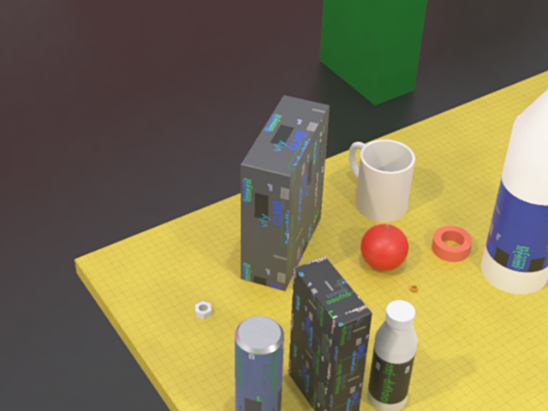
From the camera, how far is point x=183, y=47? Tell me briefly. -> 294.7cm, roughly.
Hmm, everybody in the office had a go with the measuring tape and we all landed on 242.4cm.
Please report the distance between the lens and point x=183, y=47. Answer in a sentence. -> The camera is 242.4cm from point x=183, y=47.
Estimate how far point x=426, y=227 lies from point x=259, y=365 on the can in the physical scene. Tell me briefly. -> 35.3cm
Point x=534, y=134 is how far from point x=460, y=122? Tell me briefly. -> 35.7cm
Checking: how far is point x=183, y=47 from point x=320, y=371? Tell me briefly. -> Straight line: 167.3cm.
